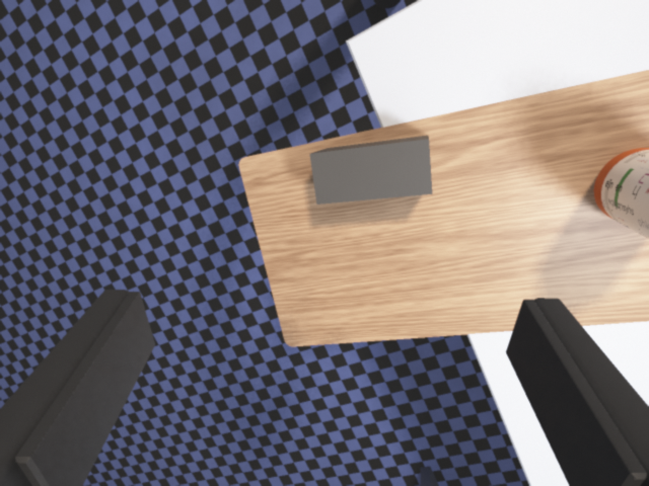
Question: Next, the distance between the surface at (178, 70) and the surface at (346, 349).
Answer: Estimated: 1075mm.

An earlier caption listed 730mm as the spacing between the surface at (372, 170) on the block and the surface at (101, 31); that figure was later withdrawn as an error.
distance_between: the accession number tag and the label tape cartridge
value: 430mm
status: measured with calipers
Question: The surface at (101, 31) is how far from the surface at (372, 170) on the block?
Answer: Estimated: 1390mm.

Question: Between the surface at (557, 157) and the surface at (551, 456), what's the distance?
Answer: About 294mm, straight-line.

